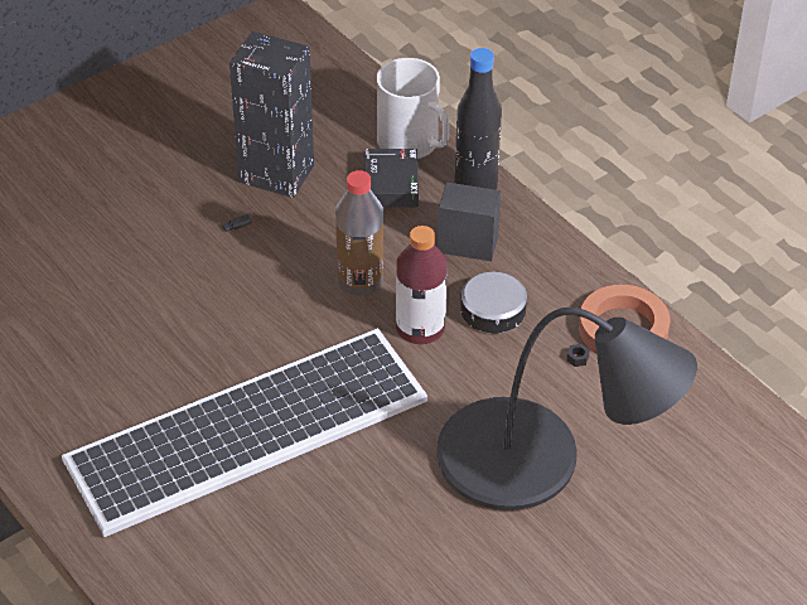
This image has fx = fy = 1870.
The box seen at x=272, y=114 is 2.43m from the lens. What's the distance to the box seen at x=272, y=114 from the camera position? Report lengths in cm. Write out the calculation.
Distance from the camera ≈ 243.0 cm (as stated)
So the depth is 243.0 cm.
